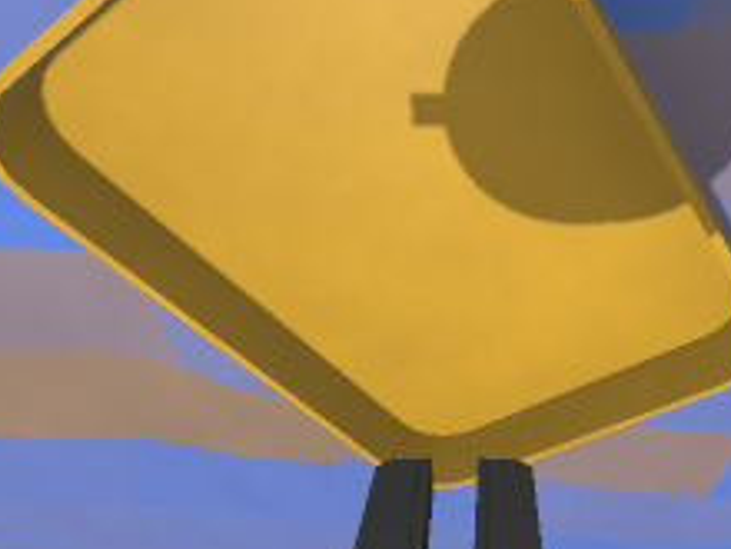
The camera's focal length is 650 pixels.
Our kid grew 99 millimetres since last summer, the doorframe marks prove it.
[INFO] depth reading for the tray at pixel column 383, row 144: 207 millimetres
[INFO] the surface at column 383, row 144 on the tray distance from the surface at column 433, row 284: 59 millimetres
